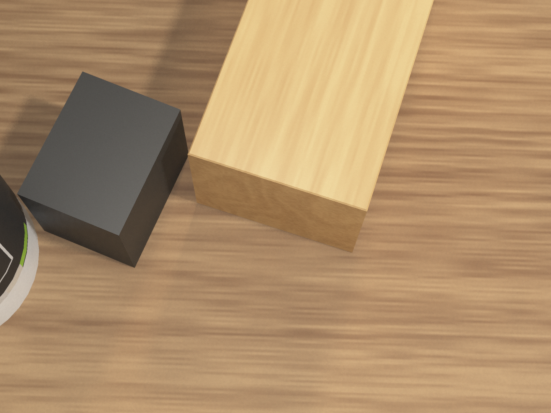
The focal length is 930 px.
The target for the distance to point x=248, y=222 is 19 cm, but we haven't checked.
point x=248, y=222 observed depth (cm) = 29.6
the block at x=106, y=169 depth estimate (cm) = 26.4
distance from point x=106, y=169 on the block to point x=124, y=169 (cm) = 0.5
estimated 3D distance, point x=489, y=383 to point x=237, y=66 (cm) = 12.1
